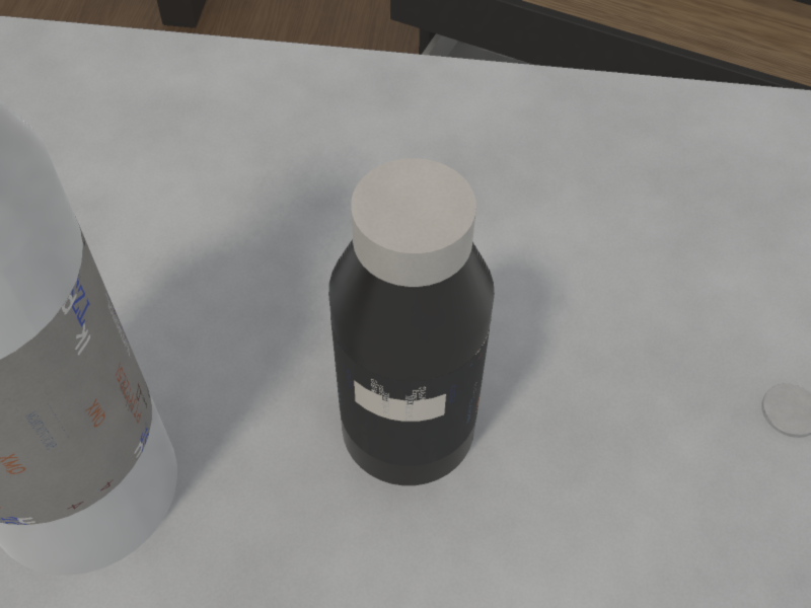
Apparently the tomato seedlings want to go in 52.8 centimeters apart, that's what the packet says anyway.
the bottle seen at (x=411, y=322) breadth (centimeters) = 4.3
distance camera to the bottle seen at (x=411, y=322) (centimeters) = 23.8
